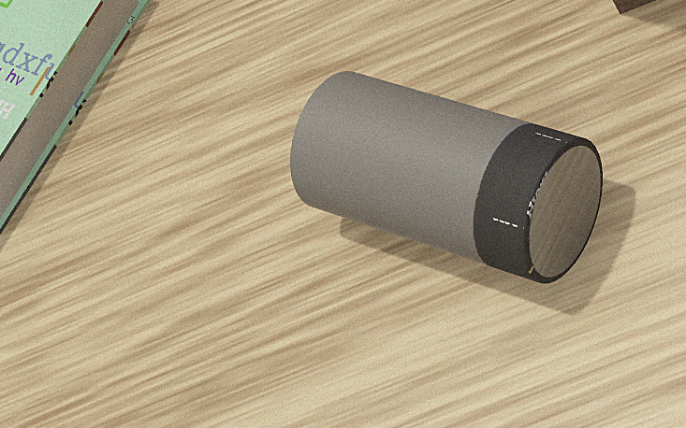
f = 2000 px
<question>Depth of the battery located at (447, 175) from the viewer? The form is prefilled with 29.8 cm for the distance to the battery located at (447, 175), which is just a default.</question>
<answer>about 33.9 cm</answer>
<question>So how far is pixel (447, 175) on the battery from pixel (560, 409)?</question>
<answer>about 4.4 cm</answer>
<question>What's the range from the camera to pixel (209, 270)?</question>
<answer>about 38.2 cm</answer>
